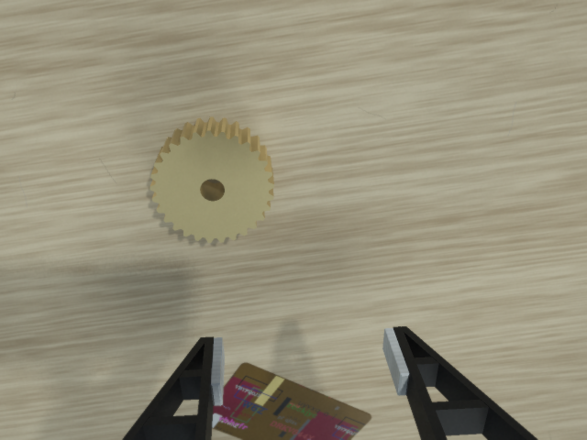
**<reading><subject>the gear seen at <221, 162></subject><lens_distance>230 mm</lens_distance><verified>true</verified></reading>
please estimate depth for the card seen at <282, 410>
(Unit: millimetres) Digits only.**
336

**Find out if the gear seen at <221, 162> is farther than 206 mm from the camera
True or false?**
true

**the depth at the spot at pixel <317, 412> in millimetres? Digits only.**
339

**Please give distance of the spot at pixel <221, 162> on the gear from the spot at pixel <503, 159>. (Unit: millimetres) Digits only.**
138

